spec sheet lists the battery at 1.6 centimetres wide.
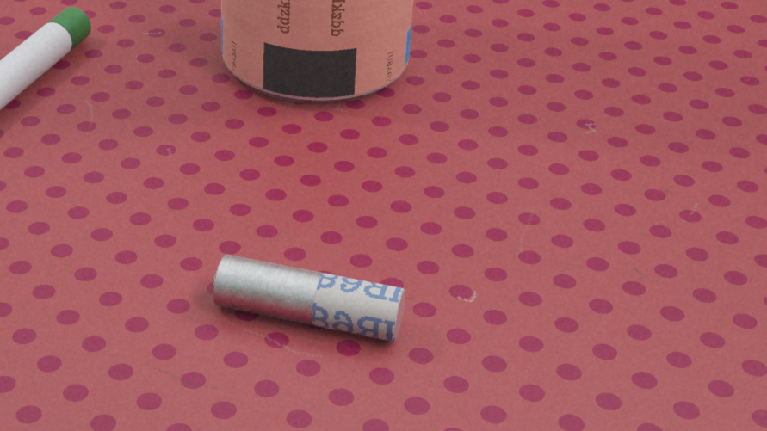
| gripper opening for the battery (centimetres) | 1.6 |
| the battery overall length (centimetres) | 5.9 |
